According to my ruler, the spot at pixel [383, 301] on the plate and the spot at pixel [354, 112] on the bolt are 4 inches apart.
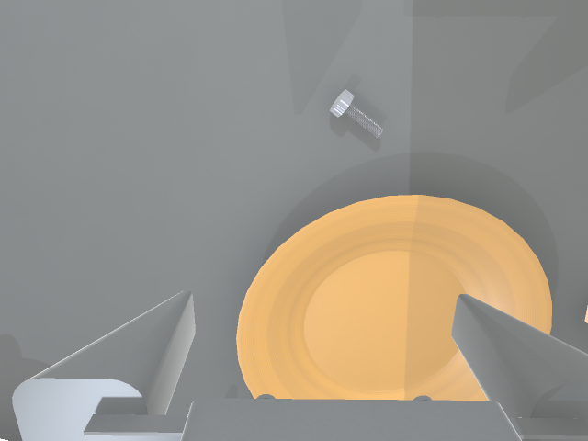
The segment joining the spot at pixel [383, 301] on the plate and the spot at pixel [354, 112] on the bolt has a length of 4 inches.
